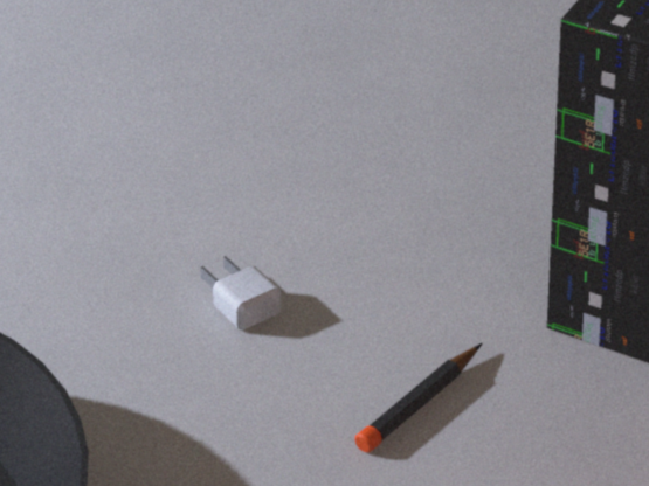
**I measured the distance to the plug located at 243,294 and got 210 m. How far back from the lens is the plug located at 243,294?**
About 1.37 m, going by the photo. Is 210 m a typo?

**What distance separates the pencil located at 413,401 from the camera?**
The camera is 1.32 m from the pencil located at 413,401.

